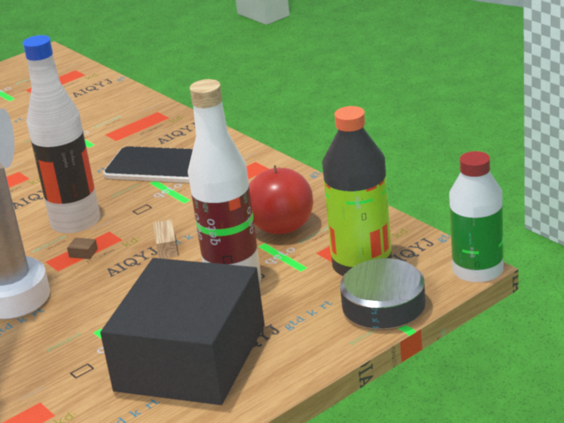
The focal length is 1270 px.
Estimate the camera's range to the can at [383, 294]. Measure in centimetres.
125
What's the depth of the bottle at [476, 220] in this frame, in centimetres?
128
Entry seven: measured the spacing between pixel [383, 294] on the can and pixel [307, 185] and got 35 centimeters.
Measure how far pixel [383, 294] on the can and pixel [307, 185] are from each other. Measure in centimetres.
35
